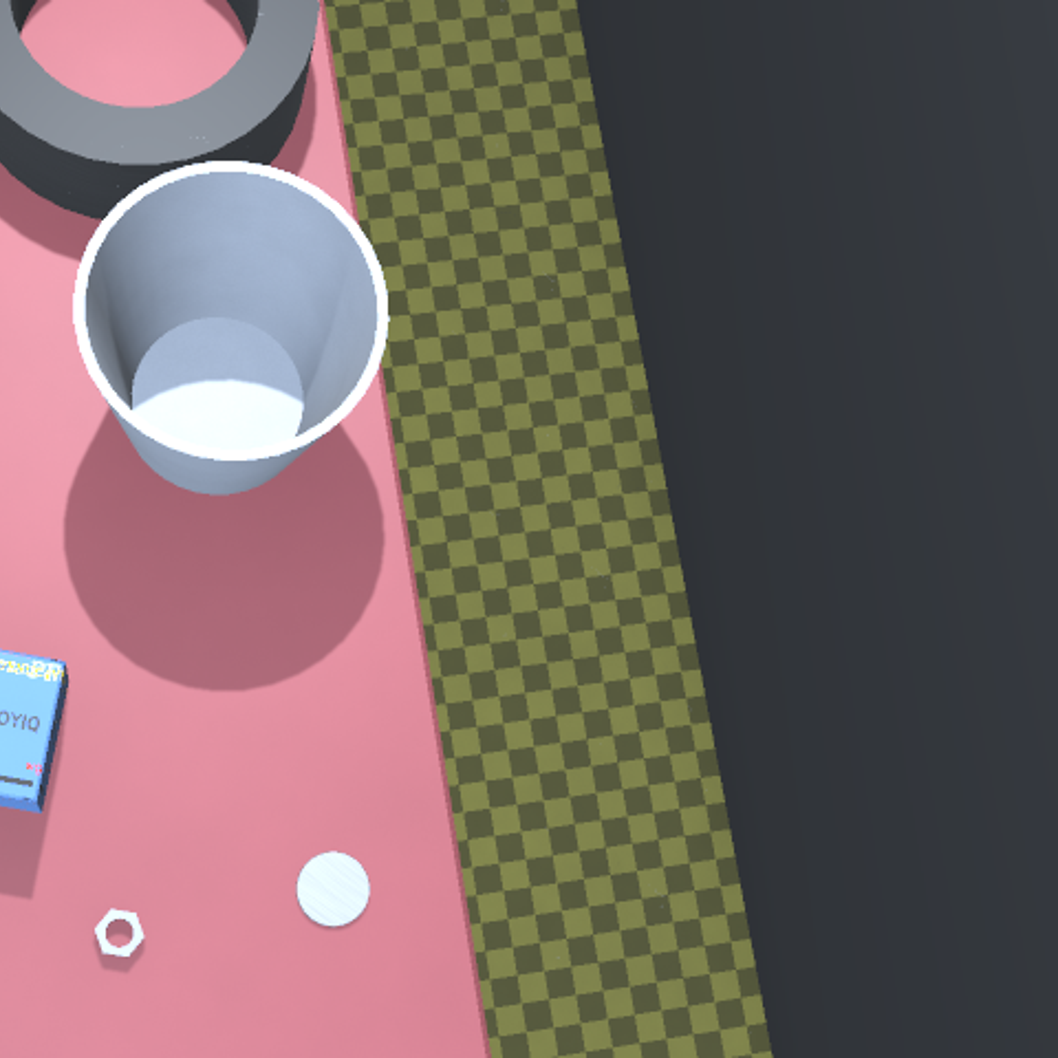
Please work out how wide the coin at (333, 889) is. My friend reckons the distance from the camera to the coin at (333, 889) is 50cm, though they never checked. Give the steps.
Depth ≈ 60.2 cm
Opposite edges: (296, 888), (369, 888)
Apparent size = 369 − 296 = 73 px
Focal length ≈ 2000 px
Real size = depth × apparent size ÷ focal length = 60.2 × 73 ÷ 2000 = 2.2 cm
